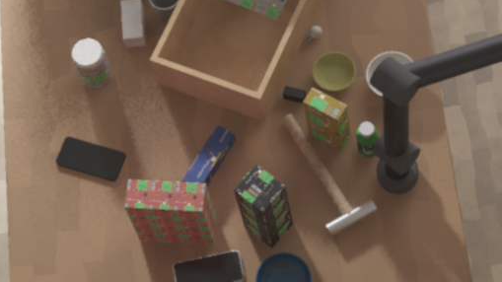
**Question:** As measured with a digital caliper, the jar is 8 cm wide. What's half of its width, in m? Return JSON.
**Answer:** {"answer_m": 0.04}

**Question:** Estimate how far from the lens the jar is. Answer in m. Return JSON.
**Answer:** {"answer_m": 4.25}

